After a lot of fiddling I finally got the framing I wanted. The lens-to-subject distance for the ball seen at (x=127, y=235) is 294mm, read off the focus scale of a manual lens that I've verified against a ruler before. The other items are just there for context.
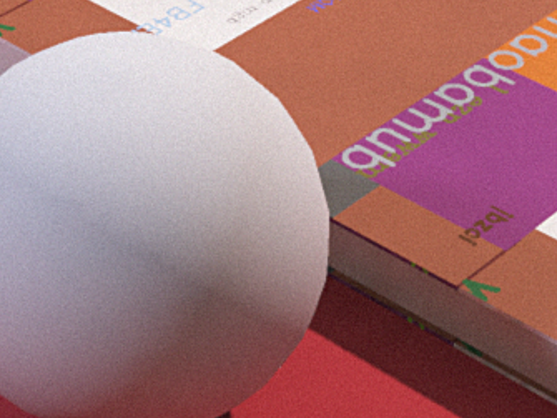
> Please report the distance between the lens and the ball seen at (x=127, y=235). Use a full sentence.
Along the camera's viewing axis, the ball seen at (x=127, y=235) is 294mm out.
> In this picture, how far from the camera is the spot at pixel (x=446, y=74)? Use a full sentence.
The spot at pixel (x=446, y=74) is at a depth of 401mm.
